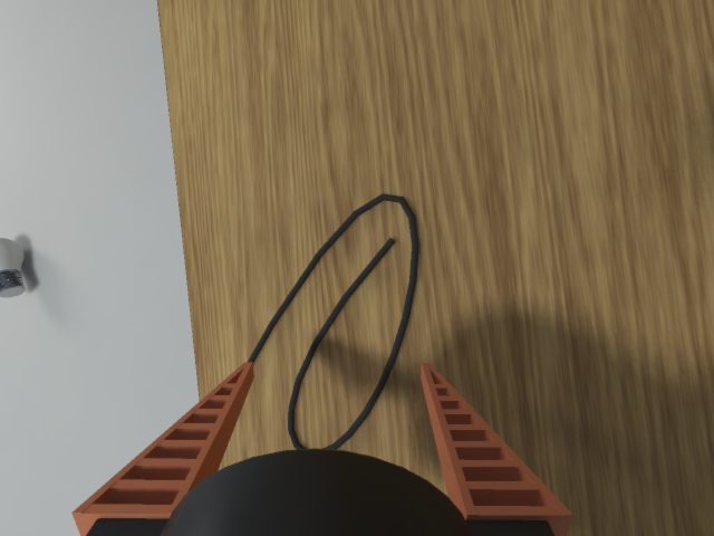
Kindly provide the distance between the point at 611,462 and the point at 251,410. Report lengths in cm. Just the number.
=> 19.1
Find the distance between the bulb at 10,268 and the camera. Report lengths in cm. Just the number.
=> 29.1
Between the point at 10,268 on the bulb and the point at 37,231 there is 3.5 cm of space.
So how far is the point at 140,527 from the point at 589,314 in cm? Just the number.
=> 18.5
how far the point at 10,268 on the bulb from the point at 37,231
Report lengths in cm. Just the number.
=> 3.5
